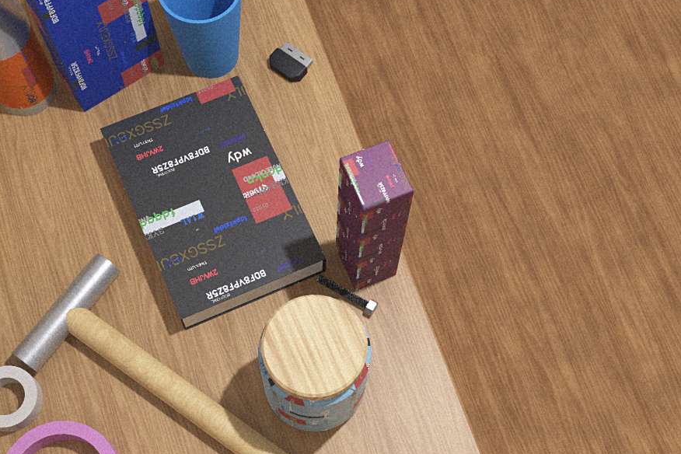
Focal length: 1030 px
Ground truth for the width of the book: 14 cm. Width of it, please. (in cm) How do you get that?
True size = 14.0 cm (given)
Answer: 14.0 cm
